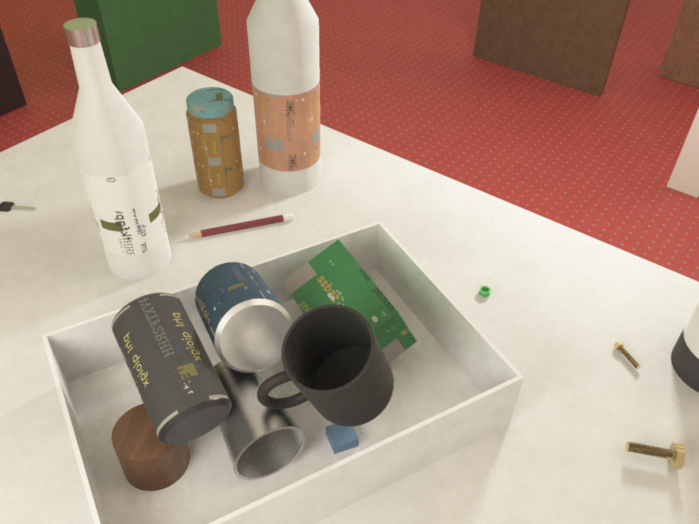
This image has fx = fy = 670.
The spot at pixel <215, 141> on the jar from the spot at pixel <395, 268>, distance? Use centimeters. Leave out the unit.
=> 29.4
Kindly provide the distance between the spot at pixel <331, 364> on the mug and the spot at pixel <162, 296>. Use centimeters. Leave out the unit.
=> 16.8
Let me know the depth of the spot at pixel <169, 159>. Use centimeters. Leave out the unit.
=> 100.7
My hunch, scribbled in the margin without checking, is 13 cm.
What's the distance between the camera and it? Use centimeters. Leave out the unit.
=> 100.7
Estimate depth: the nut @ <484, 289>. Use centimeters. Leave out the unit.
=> 80.9
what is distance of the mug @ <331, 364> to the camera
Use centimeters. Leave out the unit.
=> 63.8
